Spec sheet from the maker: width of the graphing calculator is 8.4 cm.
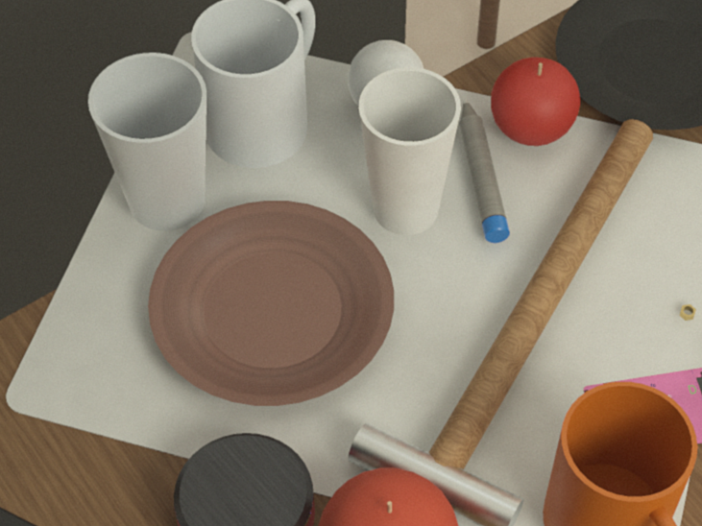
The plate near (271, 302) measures 16.4 cm across.
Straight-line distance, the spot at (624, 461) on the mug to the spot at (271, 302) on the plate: 26 cm.
